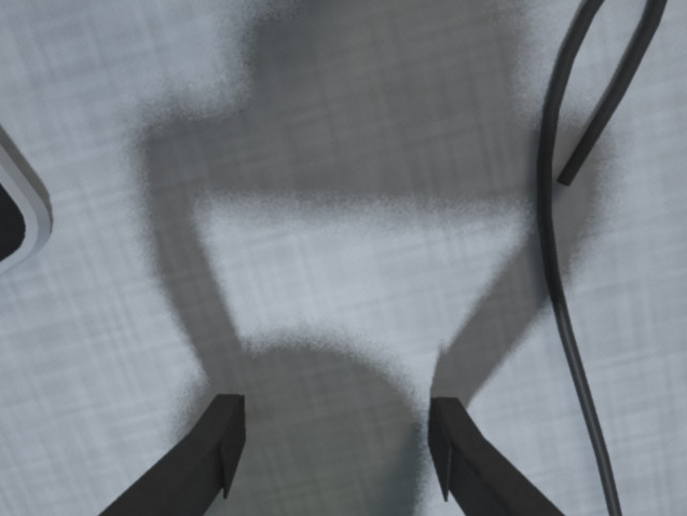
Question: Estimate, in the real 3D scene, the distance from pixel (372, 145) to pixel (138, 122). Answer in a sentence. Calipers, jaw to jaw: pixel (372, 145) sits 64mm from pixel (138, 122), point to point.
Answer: A string stretched from pixel (372, 145) to pixel (138, 122) would measure 64mm.

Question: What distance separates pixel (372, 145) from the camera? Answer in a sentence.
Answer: Relative to the camera, pixel (372, 145) sits at a depth of 128mm.

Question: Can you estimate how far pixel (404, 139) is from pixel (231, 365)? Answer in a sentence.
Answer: Between pixel (231, 365) and pixel (404, 139), the distance is 84mm.

